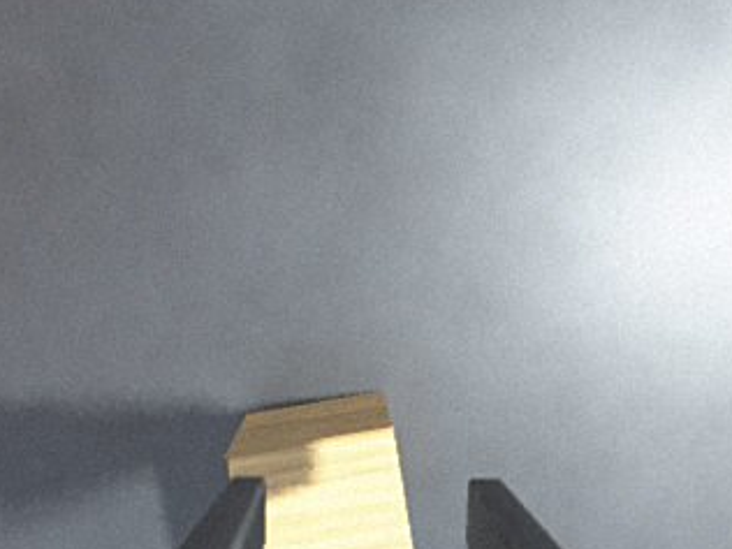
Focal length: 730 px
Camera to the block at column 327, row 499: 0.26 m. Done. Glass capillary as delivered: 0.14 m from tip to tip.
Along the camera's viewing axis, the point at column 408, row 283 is 0.318 m out.
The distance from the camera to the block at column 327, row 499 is 0.26 m.
